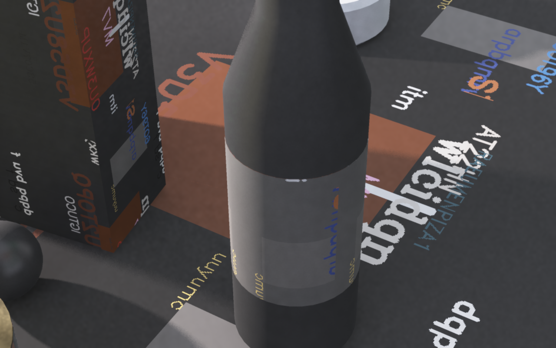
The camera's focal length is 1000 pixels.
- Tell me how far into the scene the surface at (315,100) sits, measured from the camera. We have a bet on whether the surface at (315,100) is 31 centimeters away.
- 37.7 centimeters
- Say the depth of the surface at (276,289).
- 43.9 centimeters
